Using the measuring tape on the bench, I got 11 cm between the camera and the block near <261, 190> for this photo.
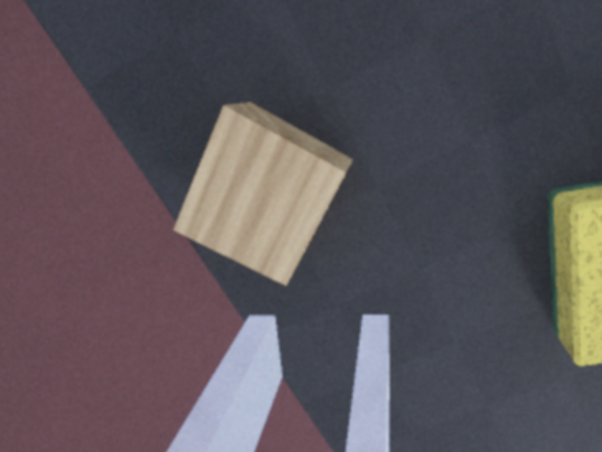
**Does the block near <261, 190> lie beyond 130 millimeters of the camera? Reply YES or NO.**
NO

